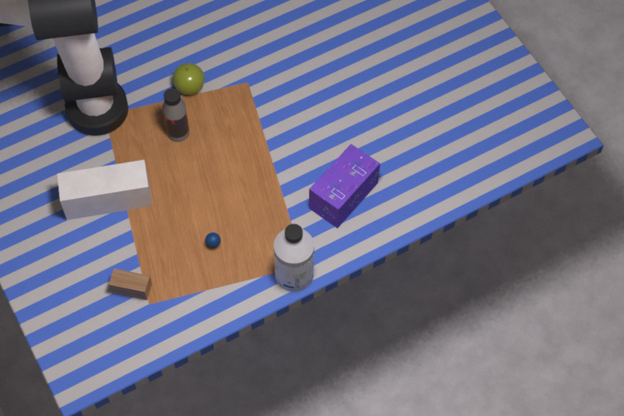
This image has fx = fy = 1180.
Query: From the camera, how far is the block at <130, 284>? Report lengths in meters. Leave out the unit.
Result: 2.05
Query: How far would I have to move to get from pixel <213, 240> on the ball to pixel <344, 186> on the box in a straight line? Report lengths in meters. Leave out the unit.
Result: 0.25
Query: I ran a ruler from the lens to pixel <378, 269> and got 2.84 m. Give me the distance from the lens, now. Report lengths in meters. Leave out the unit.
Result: 2.84
